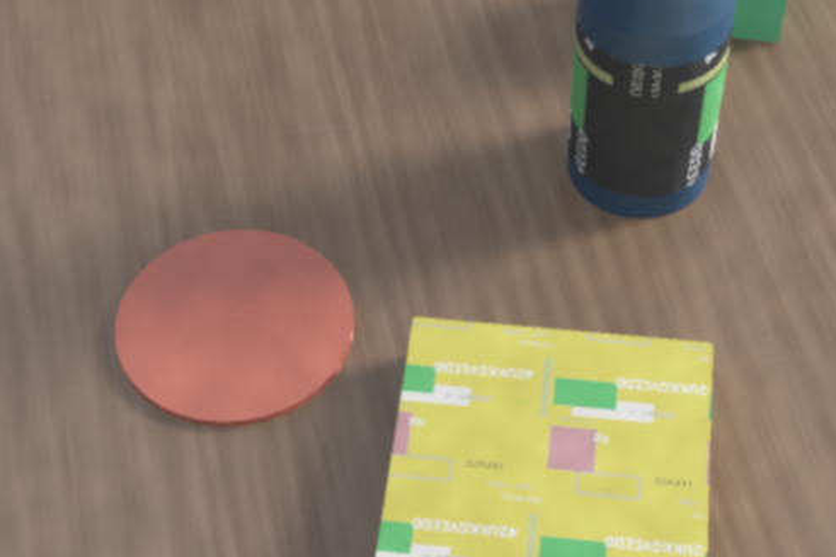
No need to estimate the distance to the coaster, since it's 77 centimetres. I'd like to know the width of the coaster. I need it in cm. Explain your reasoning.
Distance ≈ 77.0 cm, as given
Edge pixels: (116, 328), (353, 328)
Size in the image = 353 − 116 = 237 px
Focal length ≈ 1800 px
Actual size = distance × size in the image ÷ focal length = 77.0 × 237 ÷ 1800 = 10.1 cm
